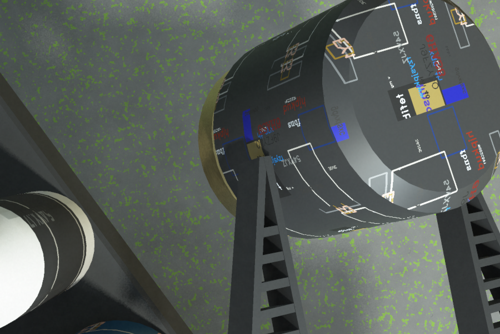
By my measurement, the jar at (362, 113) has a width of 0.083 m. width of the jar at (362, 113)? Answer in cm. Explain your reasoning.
Actual size = 8.3 cm (as stated)
There's nothing to calculate: the width is 8.3 cm.
